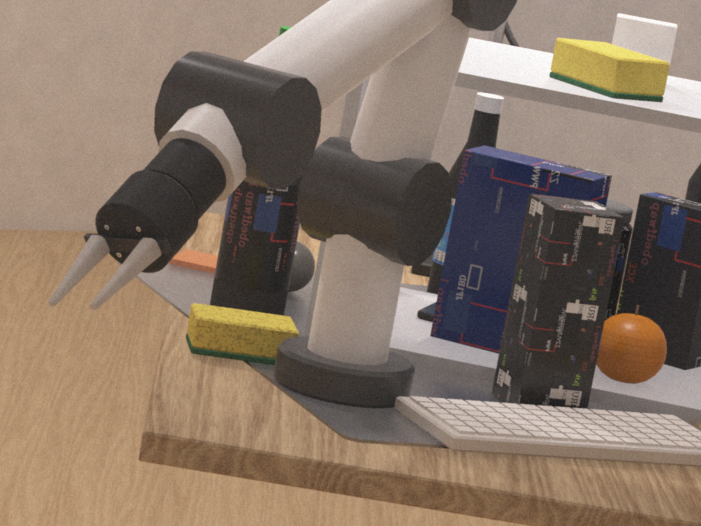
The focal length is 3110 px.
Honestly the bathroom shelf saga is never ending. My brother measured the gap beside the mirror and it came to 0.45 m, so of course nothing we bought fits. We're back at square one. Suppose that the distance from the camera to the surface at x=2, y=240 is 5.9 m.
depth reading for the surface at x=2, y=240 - 5.9 m
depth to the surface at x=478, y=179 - 2.8 m
